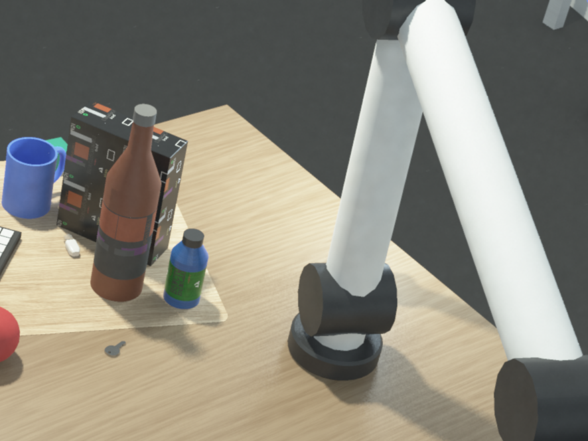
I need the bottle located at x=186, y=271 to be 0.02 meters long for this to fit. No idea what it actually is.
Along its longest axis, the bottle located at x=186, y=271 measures 0.12 meters.
